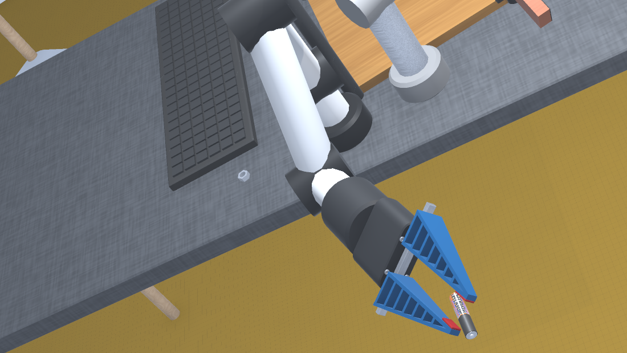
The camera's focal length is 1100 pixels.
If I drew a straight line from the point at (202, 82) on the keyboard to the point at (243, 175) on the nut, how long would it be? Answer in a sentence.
The distance from the point at (202, 82) on the keyboard to the point at (243, 175) on the nut is 212 millimetres.

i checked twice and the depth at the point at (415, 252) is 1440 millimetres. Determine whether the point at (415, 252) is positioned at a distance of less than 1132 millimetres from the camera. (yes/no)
no

